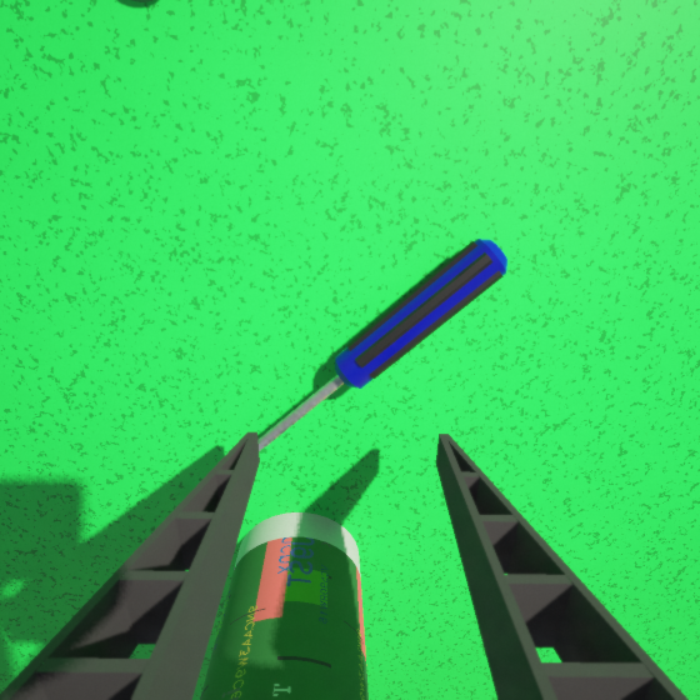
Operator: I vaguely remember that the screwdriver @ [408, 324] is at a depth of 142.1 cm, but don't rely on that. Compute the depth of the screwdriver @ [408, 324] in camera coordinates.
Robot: 14.8 cm
